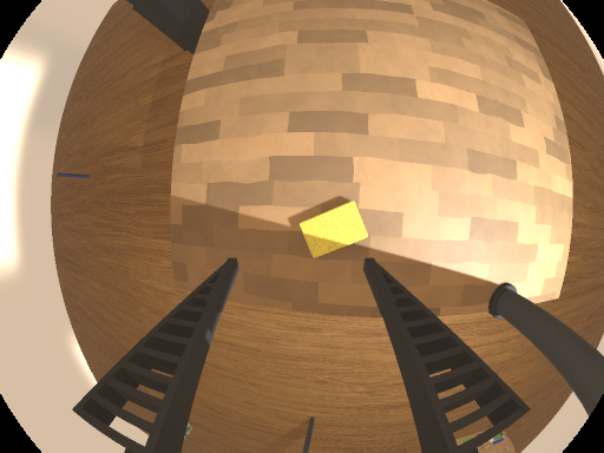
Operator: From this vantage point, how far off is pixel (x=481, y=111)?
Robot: roughly 31.6 centimeters
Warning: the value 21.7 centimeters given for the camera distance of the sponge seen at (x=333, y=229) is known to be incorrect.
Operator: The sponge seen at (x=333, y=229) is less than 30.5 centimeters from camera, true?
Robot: no
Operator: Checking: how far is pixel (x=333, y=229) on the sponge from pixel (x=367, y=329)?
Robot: roughly 91.8 centimeters
